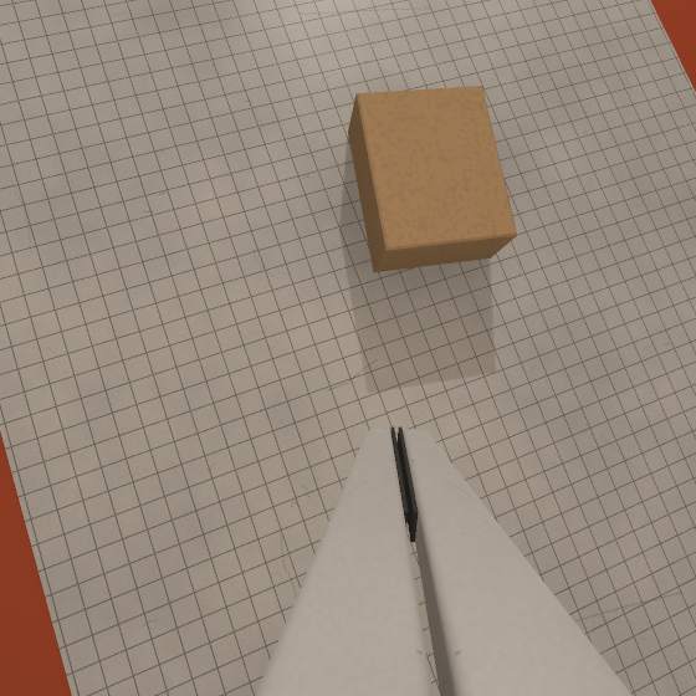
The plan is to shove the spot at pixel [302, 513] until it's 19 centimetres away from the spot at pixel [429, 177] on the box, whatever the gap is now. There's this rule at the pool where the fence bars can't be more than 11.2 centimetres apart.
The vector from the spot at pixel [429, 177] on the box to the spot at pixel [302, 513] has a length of 13.4 centimetres.
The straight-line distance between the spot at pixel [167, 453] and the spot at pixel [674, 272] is 22.9 centimetres.
